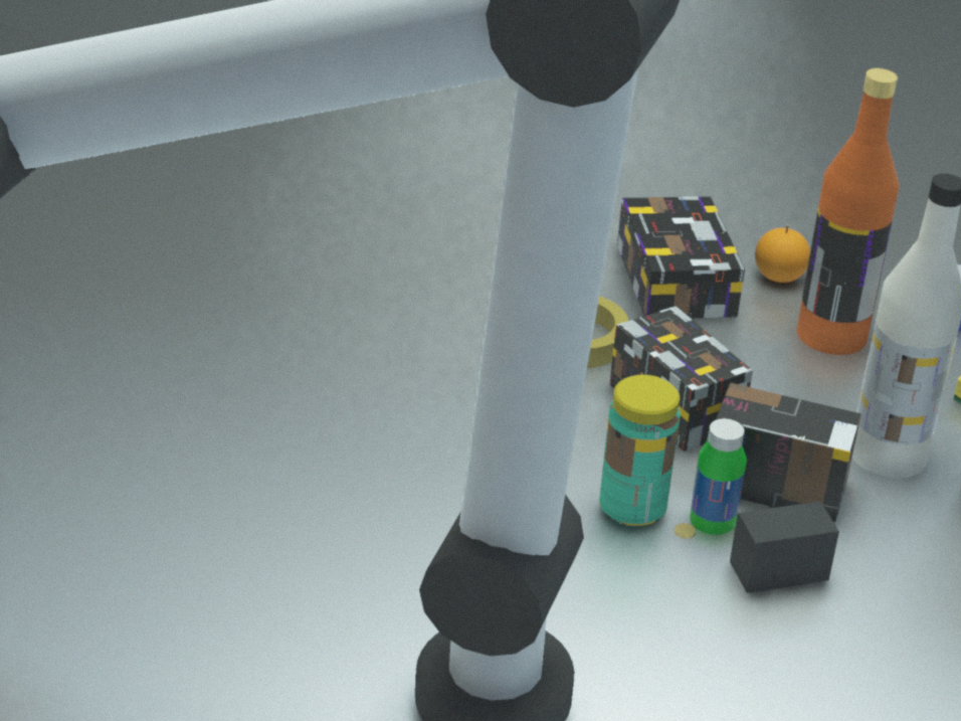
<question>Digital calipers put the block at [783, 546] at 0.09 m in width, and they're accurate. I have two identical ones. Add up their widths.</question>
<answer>0.18 m</answer>
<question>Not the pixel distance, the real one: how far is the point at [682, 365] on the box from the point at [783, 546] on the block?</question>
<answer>roughly 0.24 m</answer>
